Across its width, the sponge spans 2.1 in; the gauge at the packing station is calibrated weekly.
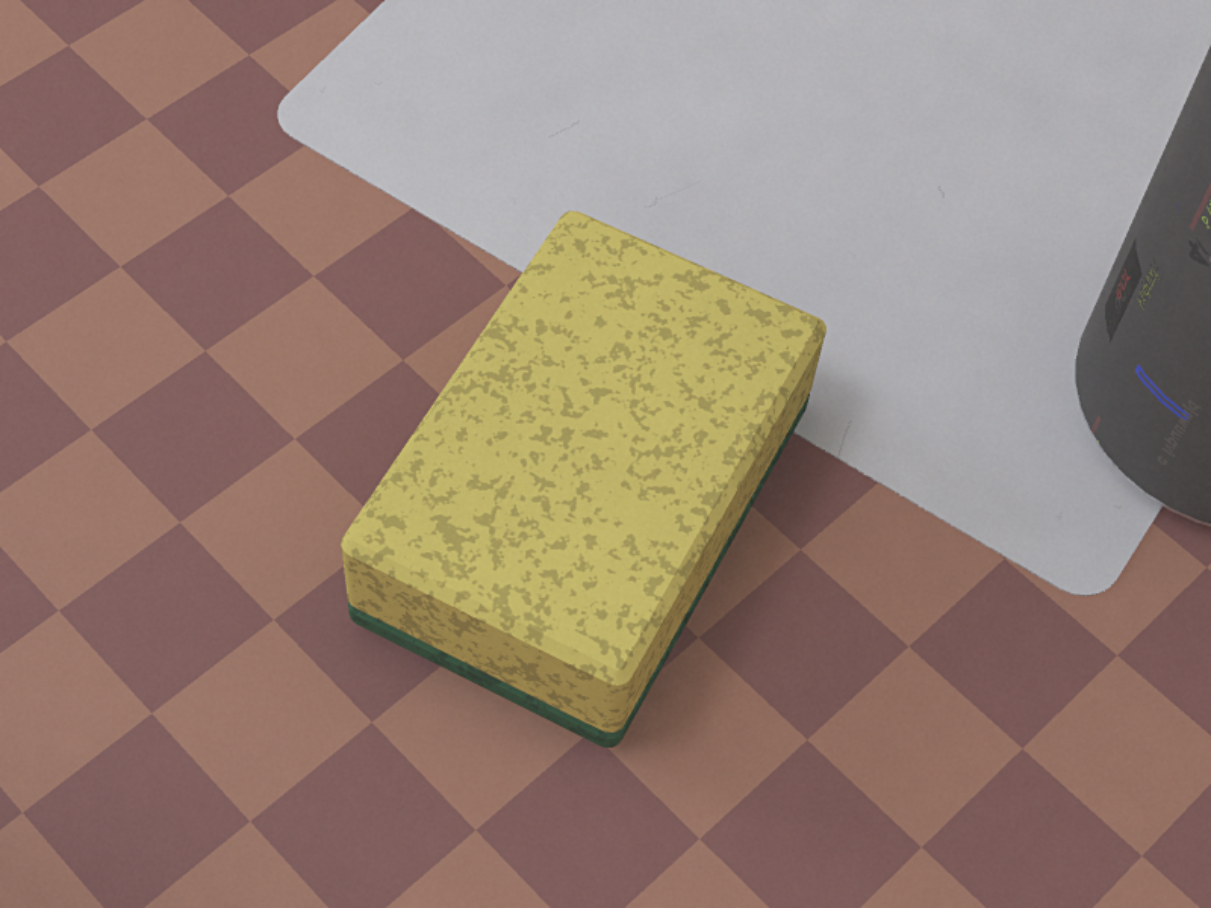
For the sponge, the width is 2.1 in.
